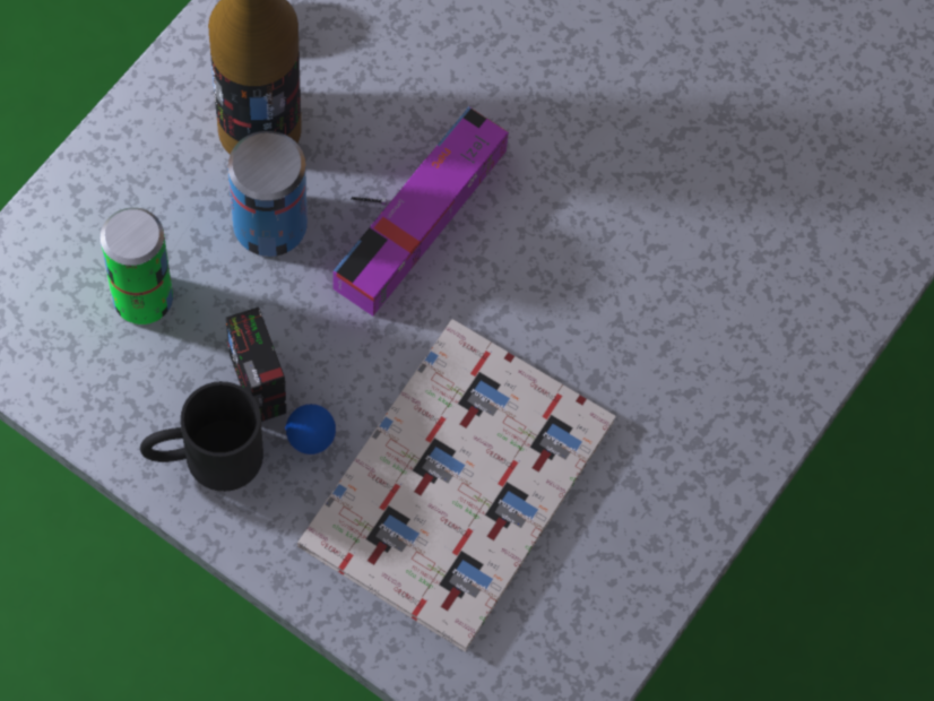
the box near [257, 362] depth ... 6.9 ft
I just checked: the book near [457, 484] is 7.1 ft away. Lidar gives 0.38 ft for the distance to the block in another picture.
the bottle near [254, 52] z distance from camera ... 7 ft
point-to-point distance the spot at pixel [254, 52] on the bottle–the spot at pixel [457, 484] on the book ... 1.3 ft
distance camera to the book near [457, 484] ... 7.1 ft
